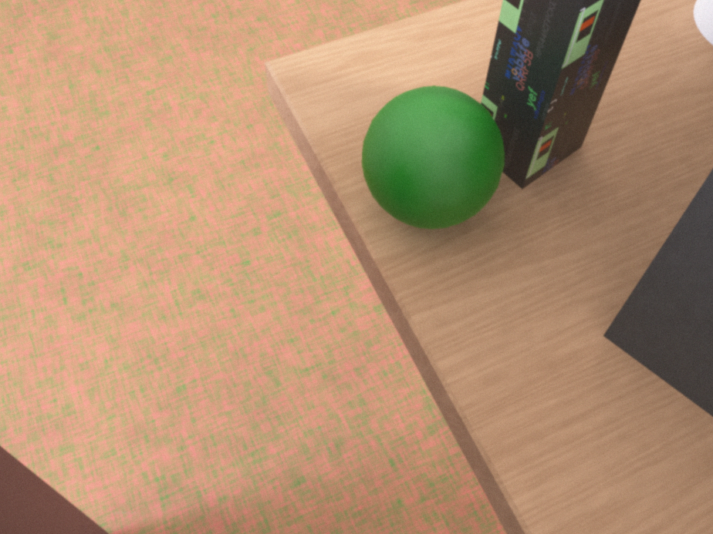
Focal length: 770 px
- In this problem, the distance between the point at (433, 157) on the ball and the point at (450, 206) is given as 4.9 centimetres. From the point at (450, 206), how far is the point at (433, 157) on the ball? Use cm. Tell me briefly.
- Straight line: 4.9 centimetres.
